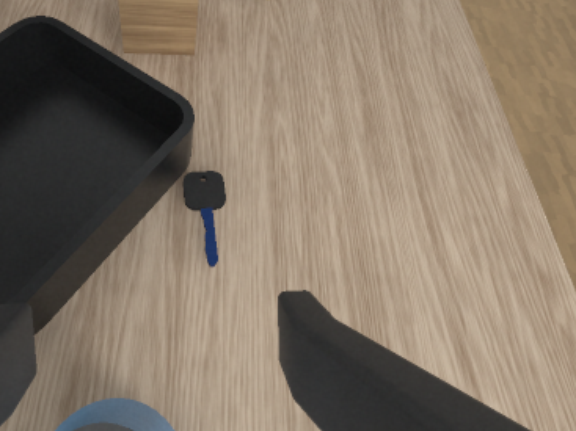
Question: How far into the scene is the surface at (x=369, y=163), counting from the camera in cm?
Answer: 29

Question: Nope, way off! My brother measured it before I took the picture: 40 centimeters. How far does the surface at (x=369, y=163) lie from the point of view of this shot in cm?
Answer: 40

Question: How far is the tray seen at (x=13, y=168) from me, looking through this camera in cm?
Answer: 31.1

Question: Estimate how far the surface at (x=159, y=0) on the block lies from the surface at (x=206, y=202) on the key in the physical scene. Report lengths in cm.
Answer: 17.7

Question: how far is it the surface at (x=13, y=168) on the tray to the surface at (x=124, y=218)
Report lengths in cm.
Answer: 11

